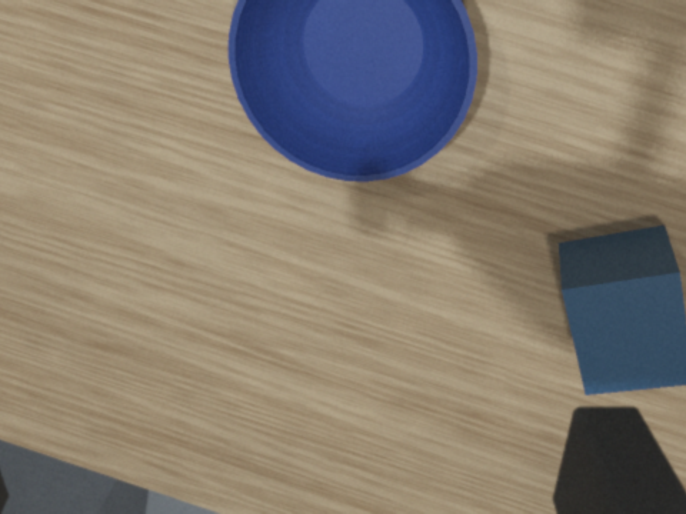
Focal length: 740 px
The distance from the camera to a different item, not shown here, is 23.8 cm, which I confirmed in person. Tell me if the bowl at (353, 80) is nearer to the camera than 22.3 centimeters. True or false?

False.

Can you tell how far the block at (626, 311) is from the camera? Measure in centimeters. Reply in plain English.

Estimated at 32.3 centimeters.

